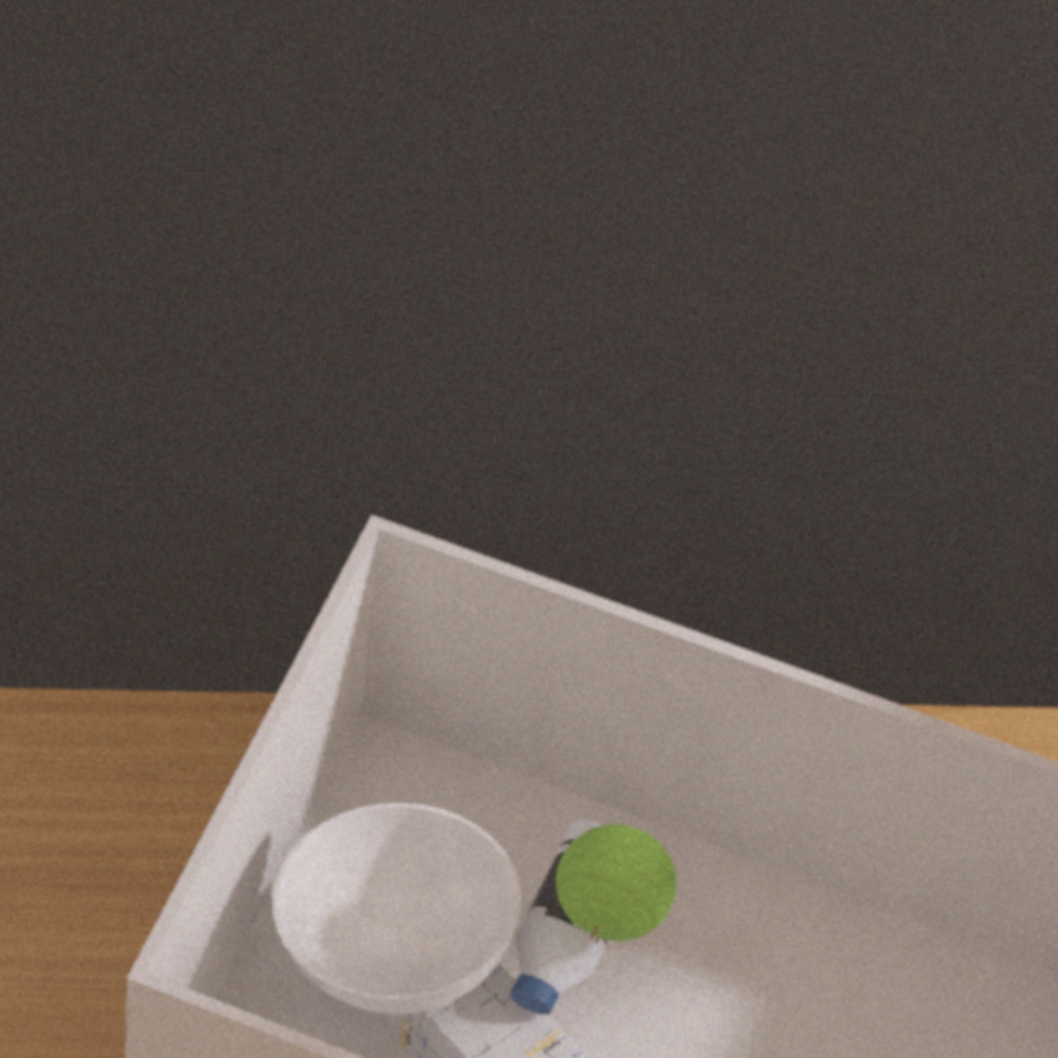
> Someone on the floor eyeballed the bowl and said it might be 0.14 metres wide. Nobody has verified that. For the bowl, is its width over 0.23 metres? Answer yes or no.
no
